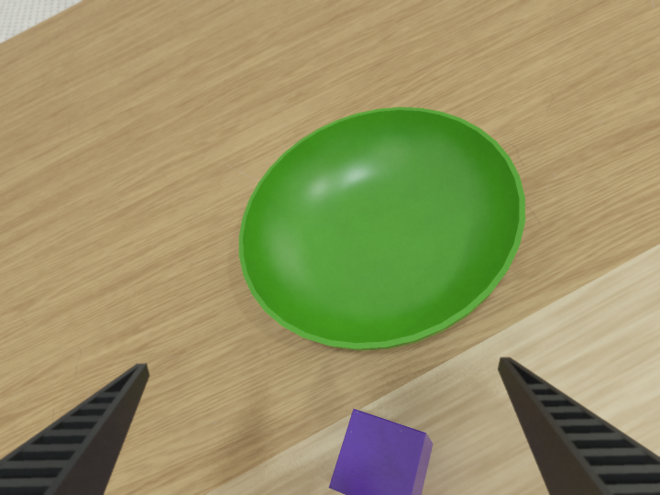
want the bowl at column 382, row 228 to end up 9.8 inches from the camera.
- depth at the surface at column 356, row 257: 11.7 inches
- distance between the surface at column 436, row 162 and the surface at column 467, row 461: 7.4 inches
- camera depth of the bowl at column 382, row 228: 12 inches
